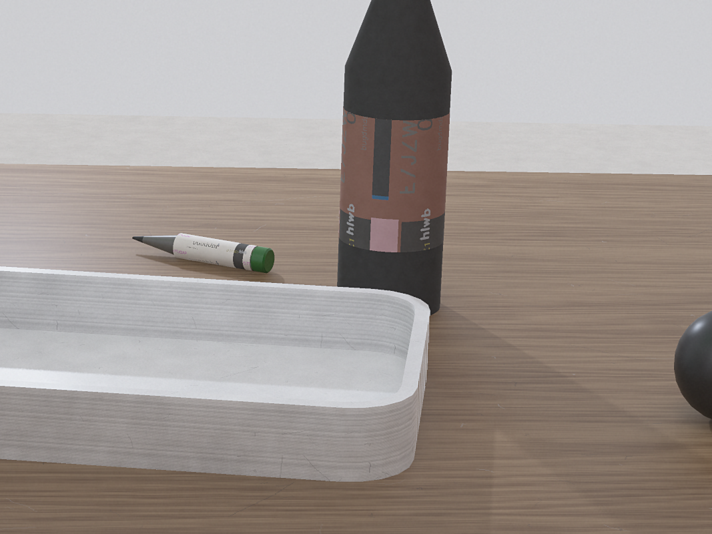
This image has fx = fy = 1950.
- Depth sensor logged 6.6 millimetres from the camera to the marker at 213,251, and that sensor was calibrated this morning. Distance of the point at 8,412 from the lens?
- about 876 millimetres
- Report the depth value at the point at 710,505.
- about 861 millimetres
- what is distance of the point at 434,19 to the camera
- about 1072 millimetres
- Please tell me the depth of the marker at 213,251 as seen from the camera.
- It looks closer to 1180 millimetres, so I'd double-check that 6.6 millimetres.
